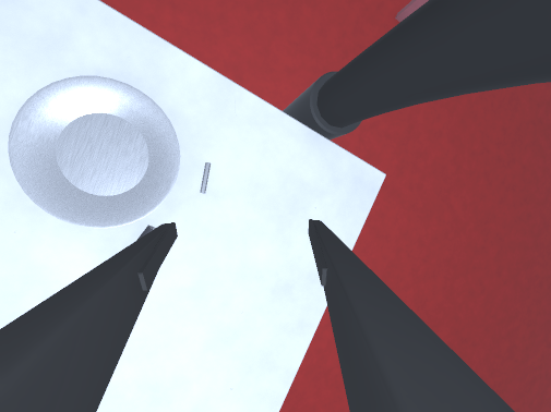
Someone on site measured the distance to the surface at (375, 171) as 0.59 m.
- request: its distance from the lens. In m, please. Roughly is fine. 0.59 m
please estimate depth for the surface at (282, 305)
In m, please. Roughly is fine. roughly 0.55 m
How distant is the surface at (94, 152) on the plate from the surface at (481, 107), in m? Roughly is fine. roughly 2.63 m
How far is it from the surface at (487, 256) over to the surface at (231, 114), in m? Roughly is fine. roughly 2.59 m
